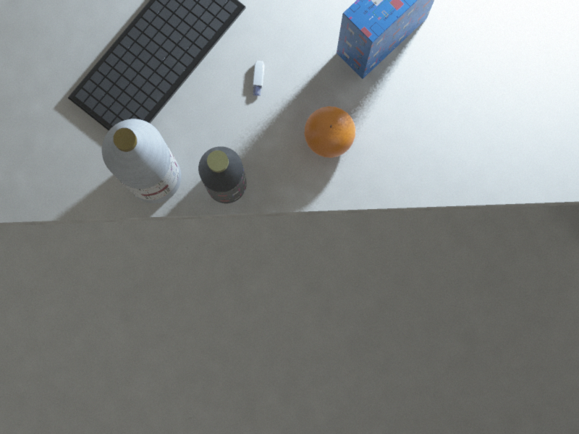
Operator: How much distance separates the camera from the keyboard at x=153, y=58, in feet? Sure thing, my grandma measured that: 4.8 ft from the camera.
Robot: 4.8 ft.
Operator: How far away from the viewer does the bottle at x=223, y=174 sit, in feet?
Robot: 4.3 ft.
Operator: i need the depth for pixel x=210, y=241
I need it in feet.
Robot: 7 ft.
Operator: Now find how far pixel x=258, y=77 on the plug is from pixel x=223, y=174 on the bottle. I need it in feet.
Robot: 0.7 ft.
